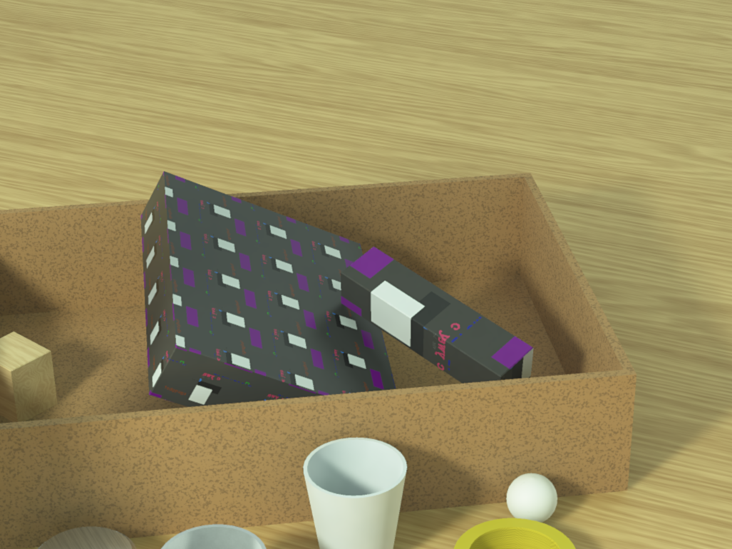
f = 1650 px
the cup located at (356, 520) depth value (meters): 1.3
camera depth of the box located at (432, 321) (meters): 1.46
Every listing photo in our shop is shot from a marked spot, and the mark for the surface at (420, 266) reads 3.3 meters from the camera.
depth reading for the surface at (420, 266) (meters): 3.3
